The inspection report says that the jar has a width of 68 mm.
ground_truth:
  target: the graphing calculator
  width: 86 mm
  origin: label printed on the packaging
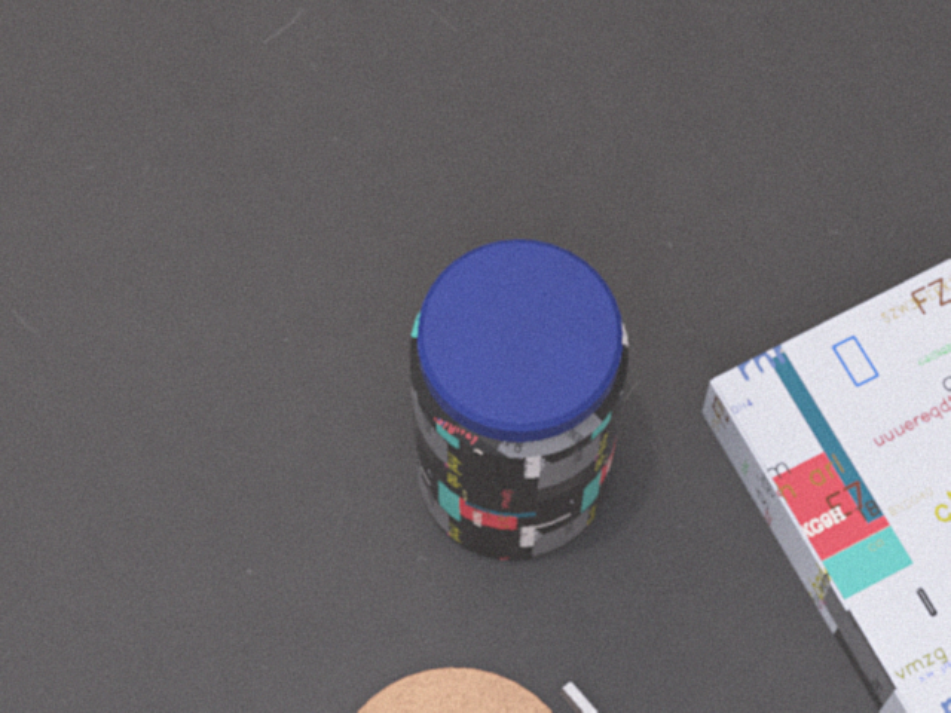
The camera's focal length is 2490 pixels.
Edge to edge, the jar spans 68 mm.
